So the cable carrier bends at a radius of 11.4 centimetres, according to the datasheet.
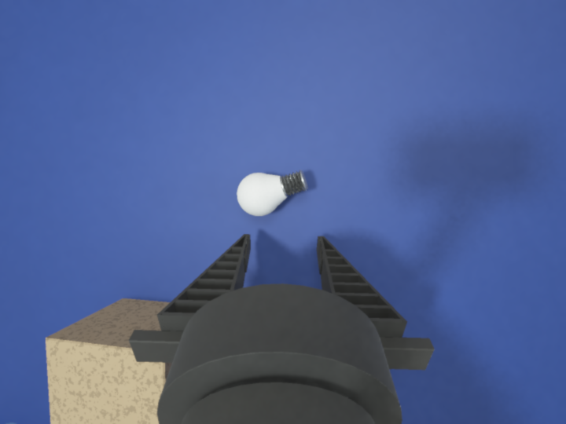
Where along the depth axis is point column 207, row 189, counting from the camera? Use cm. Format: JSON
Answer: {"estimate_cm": 21.3}
